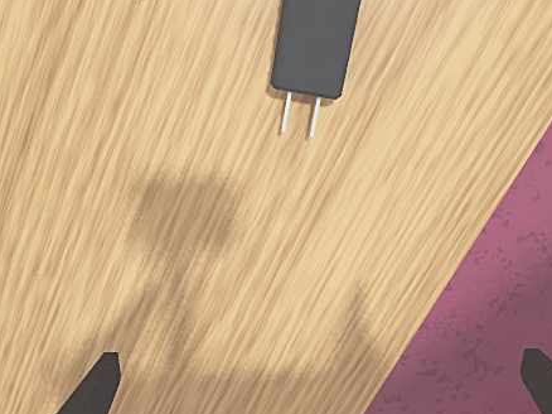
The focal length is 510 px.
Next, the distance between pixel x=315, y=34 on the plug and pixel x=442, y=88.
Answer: 2.7in
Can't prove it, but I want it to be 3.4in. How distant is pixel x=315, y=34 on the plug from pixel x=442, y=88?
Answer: 2.7in
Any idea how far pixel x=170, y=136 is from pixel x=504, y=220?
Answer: 6.6in
